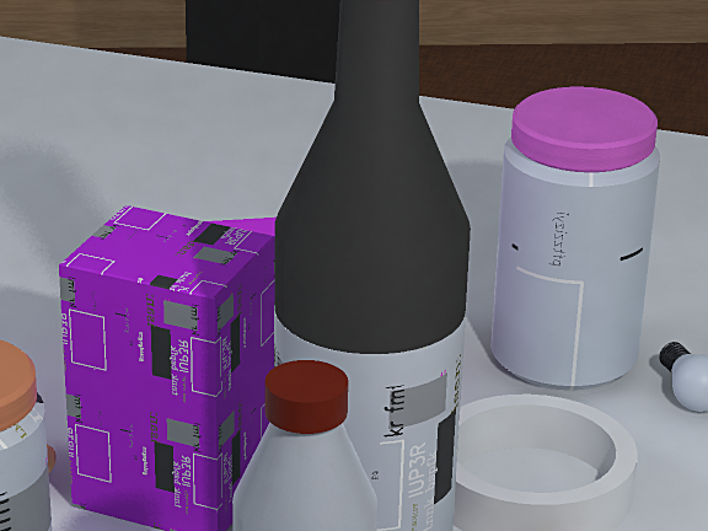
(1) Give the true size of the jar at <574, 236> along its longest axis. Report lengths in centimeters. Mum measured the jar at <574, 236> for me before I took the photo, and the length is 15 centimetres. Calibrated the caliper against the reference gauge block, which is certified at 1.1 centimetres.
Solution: 15
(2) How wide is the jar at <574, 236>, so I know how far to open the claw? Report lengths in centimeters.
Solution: 7.3
